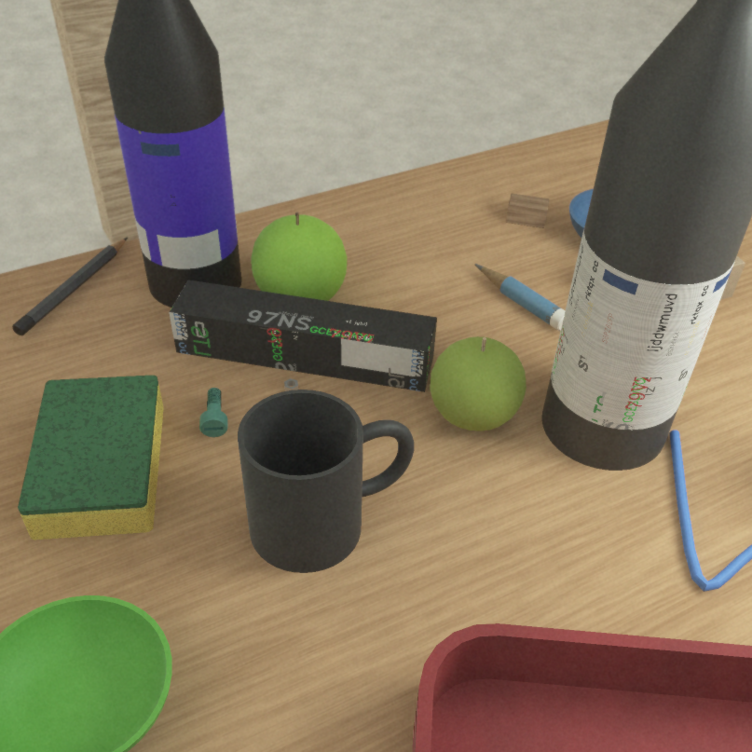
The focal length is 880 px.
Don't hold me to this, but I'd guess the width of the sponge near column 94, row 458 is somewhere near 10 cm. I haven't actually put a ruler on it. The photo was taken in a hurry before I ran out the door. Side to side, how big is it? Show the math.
Depth ≈ 55.8 cm
Edge pixels: (30, 451), (159, 462)
Size in the image = √((159 − 30)² + (462 − 451)²) = 129 px
Physical size = depth × size in the image ÷ focal length = 55.8 × 129 ÷ 880 = 8.2 cm
